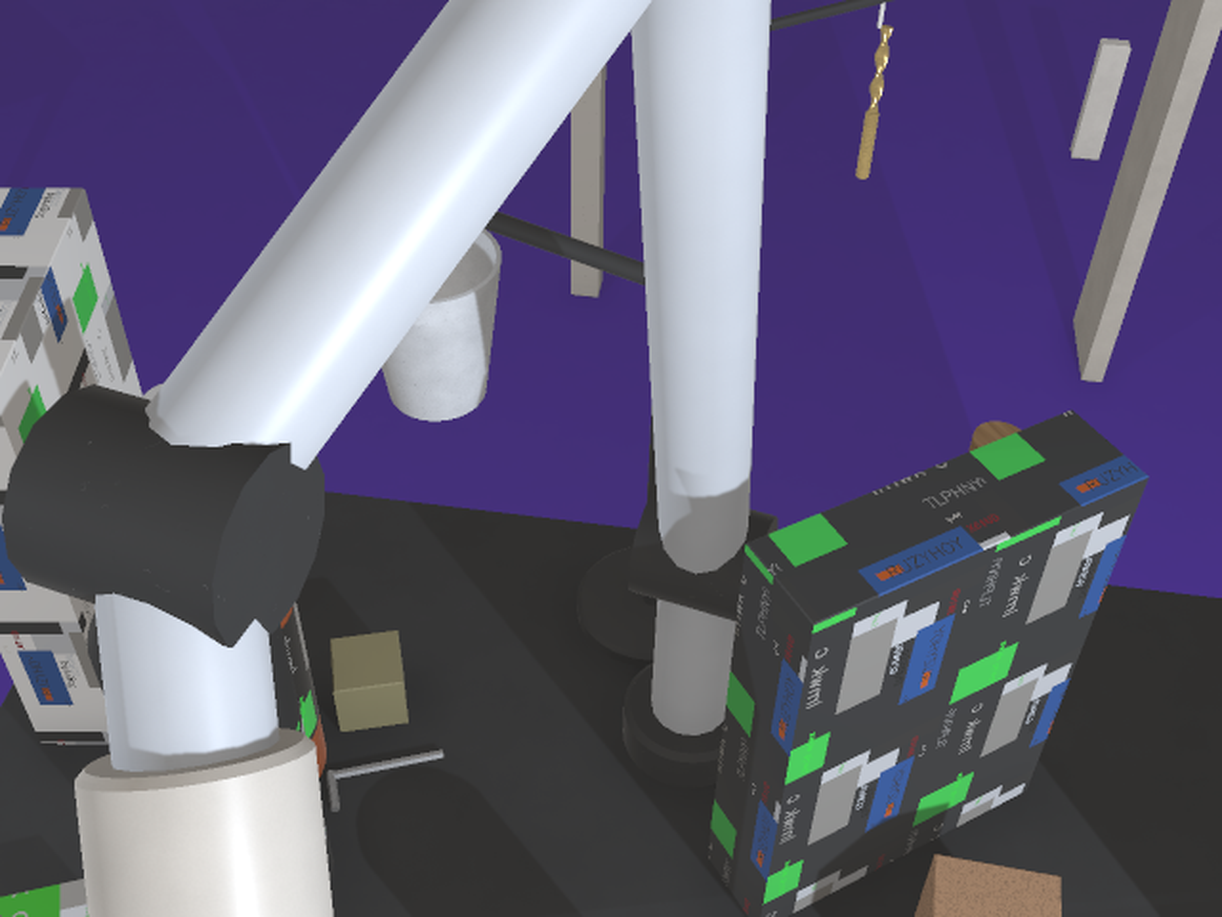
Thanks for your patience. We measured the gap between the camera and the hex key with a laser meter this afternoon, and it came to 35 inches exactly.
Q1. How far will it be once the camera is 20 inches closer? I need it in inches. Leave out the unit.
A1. 15

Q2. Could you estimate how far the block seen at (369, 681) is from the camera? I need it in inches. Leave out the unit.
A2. 35

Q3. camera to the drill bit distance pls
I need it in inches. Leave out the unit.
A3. 26.8

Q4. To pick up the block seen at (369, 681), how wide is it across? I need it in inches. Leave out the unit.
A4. 1.7

